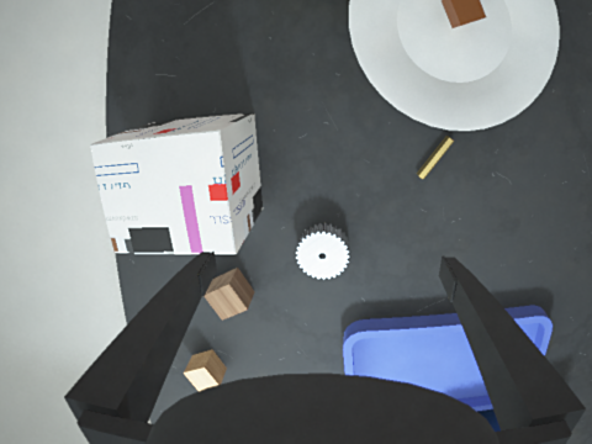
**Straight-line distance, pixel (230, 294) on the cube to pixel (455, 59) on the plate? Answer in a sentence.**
The 3D distance between pixel (230, 294) on the cube and pixel (455, 59) on the plate comes to 25.1 cm.

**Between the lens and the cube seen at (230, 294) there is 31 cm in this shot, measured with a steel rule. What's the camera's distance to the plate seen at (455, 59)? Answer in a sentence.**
In camera coordinates, the plate seen at (455, 59) has a depth of 23.9 cm.

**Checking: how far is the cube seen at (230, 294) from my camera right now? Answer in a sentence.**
The camera depth at the cube seen at (230, 294) is 31 cm.

